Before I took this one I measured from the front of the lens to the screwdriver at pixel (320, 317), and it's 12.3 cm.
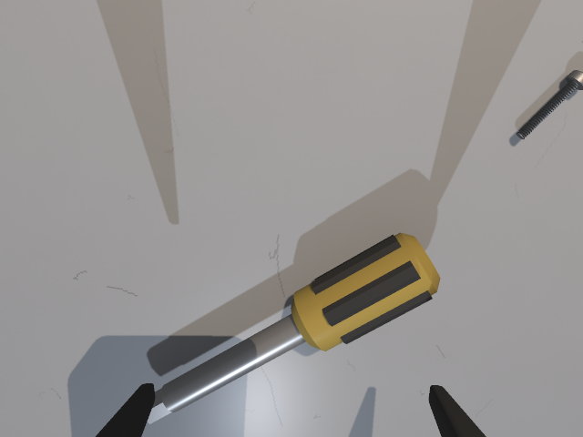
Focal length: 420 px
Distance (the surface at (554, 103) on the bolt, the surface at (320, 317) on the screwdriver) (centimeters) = 9.1
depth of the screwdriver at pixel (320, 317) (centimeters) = 12.3
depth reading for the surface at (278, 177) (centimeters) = 12.9
